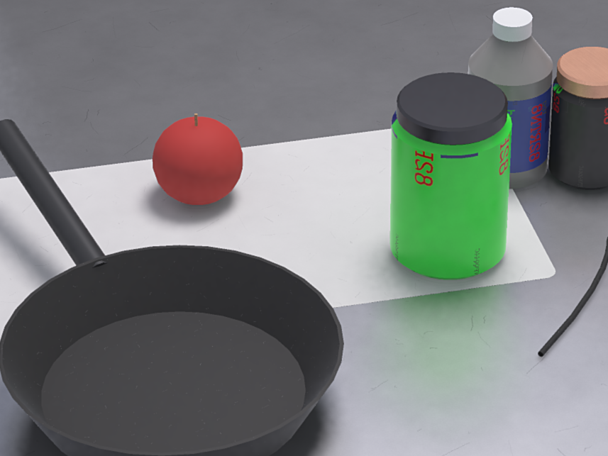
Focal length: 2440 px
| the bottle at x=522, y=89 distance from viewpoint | 1.88 m. |
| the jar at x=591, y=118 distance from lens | 1.89 m. |
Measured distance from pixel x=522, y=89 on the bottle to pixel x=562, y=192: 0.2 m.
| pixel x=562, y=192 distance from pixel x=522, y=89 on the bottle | 0.2 m. |
